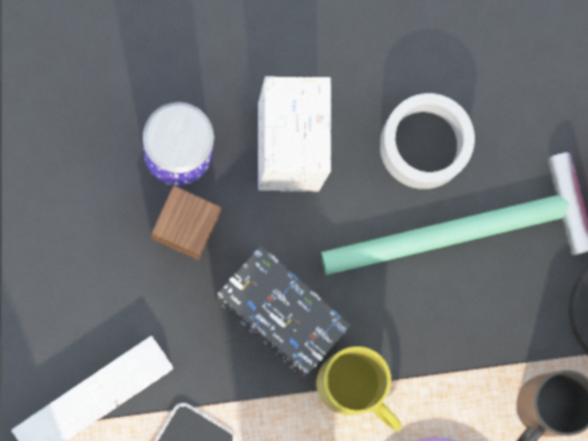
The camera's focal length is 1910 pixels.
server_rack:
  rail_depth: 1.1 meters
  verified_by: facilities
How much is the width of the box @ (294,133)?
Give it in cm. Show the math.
Depth ≈ 197.1 cm
Opposite edges: (259, 134), (328, 134)
Apparent size = 328 - 259 = 69 px
Actual size = depth · apparent size / focal length = 197.1 · 69 / 1910 = 7.1 cm
